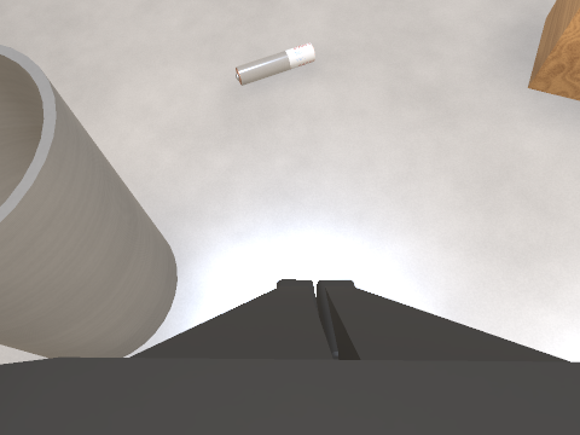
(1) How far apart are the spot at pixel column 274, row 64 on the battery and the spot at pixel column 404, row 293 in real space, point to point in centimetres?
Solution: About 13.8 centimetres
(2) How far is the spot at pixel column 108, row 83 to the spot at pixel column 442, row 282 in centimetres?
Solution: About 21 centimetres
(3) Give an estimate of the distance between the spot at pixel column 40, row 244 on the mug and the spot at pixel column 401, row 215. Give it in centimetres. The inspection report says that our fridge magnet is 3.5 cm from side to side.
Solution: About 15.2 centimetres
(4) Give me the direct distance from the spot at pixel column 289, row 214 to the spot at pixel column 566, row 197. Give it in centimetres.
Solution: About 12.6 centimetres
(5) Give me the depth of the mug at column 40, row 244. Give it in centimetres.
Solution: About 9.9 centimetres
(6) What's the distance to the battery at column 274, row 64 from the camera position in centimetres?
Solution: About 23.6 centimetres
